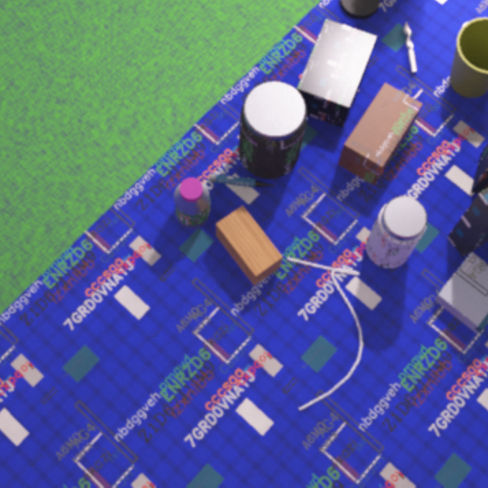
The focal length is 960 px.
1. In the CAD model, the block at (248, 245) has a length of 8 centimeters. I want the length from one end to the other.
8 centimeters
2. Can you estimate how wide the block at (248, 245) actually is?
4 centimeters
